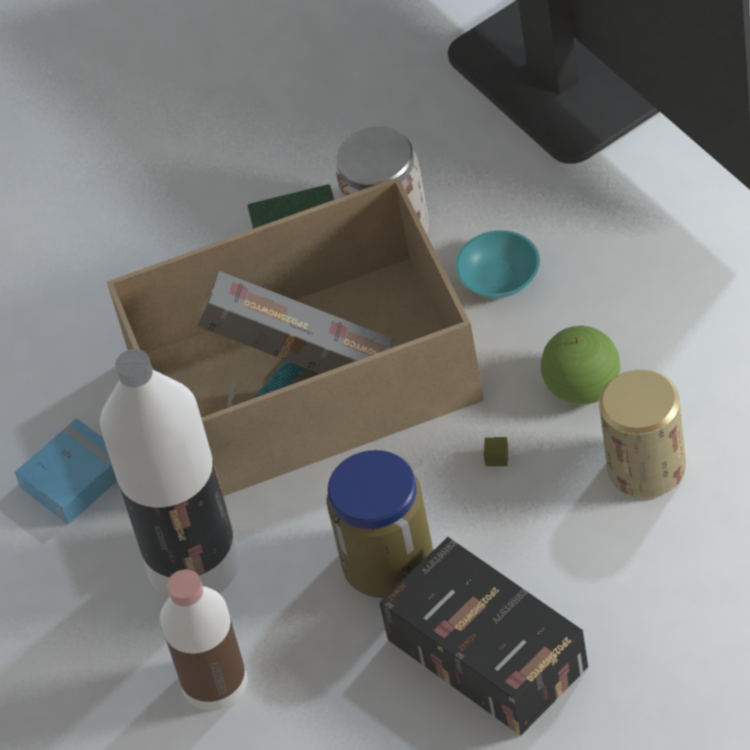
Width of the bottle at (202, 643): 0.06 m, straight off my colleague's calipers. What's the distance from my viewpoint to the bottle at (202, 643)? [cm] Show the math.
True size ~ 6.0 cm (from the question)
Edge pixels: (170, 649), (233, 629)
Size in pixels = sqrt((233 - 170)**2 + (649 - 629)**2) = 66 px
Focal length ~ 3400 px
Depth = focal length * true size / size in pixels = 3400 * 6.0 / 66 = 309.1 cm
